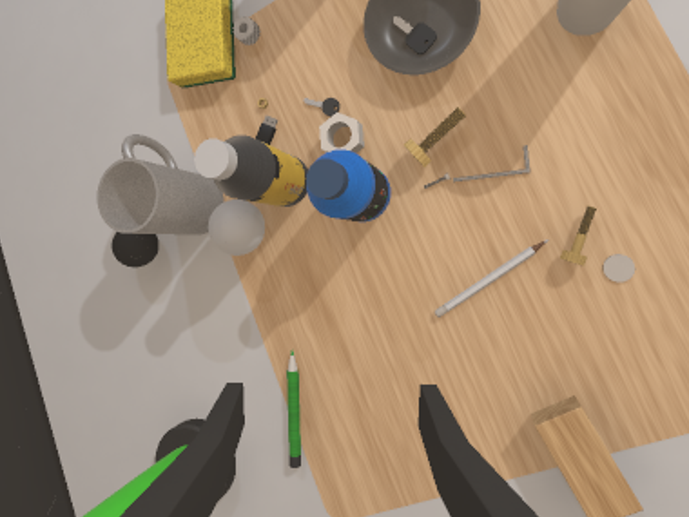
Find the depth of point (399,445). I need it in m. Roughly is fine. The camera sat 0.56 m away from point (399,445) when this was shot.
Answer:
0.56 m, going by the figure you gave.
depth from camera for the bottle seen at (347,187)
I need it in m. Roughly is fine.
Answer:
That's 0.44 m.
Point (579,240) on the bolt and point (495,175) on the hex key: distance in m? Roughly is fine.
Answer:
It comes to 0.11 m.
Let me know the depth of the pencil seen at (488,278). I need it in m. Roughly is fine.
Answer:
Depth: 0.52 m.
